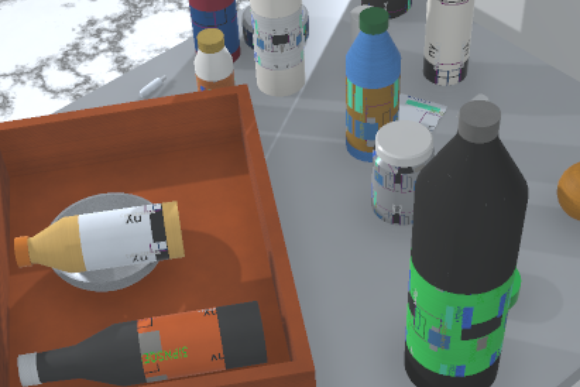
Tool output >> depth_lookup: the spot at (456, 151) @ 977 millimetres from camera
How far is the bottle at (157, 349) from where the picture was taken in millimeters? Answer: 1171 millimetres
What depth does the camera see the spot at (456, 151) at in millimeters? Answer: 977 millimetres
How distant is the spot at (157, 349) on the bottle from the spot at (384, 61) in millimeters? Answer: 471 millimetres
